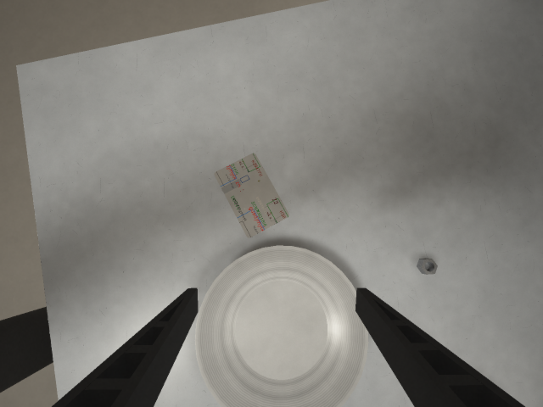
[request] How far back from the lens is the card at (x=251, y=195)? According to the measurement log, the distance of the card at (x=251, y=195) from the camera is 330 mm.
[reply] From what you told me, 330 mm.
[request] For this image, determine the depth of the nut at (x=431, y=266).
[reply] It's 318 mm away.
